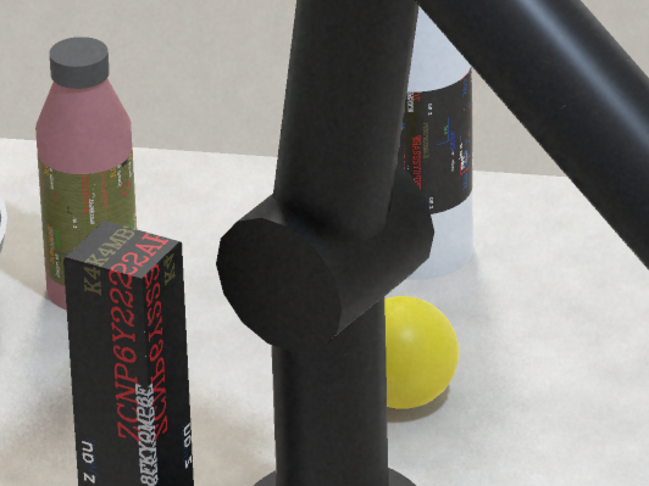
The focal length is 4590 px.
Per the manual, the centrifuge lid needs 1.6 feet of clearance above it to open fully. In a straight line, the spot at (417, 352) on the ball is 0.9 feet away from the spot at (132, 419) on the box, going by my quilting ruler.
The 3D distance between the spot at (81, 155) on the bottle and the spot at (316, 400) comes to 1.1 feet.
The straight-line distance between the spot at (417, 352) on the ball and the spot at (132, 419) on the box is 0.9 feet.
